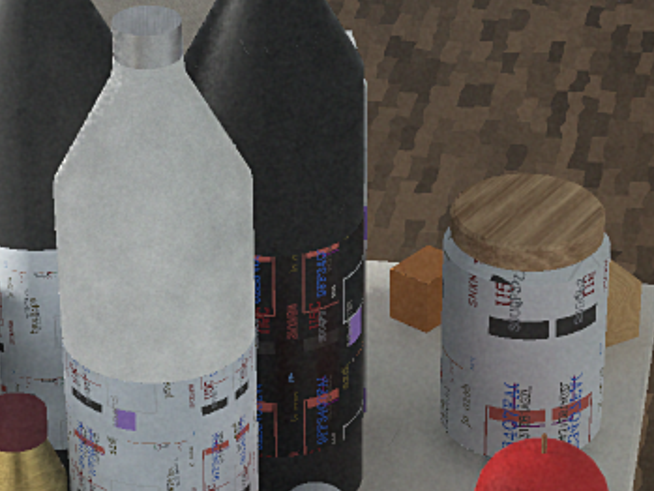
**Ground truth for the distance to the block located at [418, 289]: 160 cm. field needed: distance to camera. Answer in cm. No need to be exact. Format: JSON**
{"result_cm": 160}

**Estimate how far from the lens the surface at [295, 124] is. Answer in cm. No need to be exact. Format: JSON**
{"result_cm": 134}

